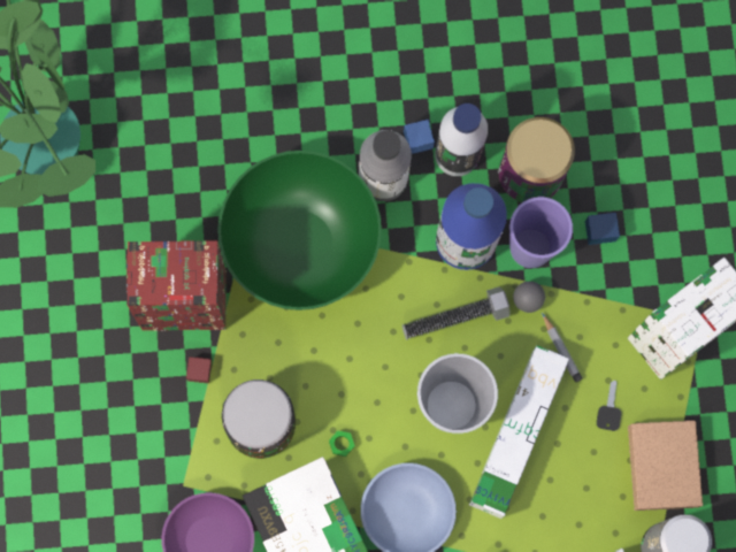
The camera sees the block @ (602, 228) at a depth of 7 feet.
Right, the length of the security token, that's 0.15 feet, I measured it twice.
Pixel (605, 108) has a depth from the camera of 7.1 feet.
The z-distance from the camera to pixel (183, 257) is 6.4 feet.
